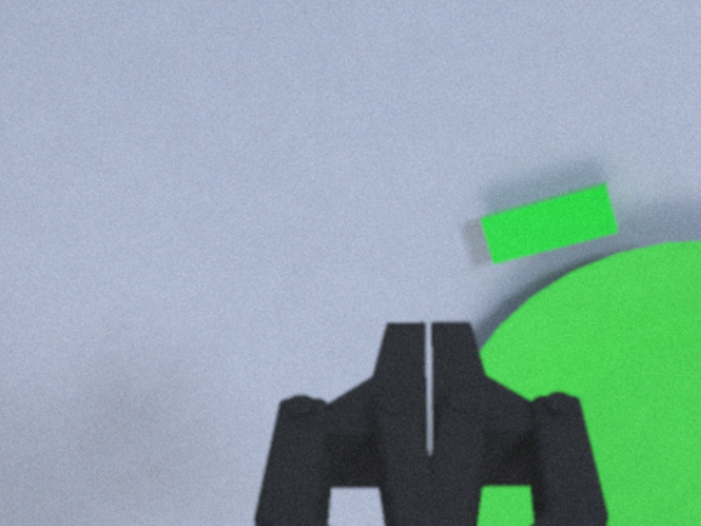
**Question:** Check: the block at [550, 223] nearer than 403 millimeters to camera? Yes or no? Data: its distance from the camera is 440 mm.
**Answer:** no

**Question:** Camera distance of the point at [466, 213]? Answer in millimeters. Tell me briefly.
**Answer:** 470 millimeters.

